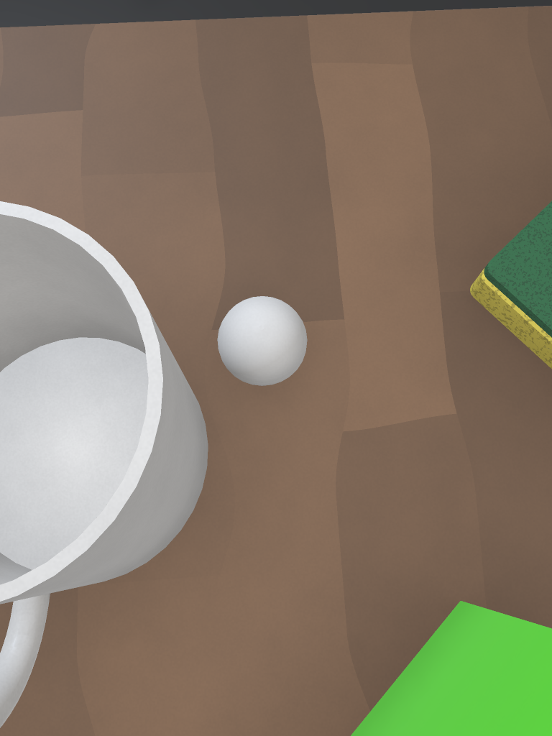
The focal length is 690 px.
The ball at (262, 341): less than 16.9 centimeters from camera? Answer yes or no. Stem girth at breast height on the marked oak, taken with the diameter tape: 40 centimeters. No.
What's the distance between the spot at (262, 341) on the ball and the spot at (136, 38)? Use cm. 14.8 centimeters.
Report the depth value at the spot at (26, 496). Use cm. 22.9 centimeters.
